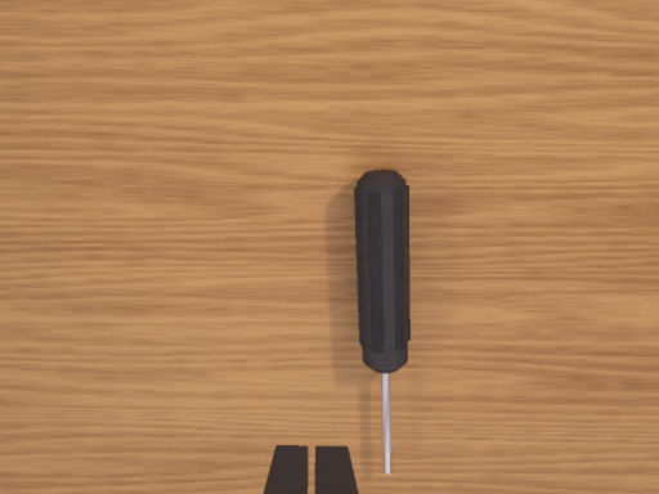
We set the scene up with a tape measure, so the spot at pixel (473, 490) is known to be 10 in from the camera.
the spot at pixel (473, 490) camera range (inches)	10
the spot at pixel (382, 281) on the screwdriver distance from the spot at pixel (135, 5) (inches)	5
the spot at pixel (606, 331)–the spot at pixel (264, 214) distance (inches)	5
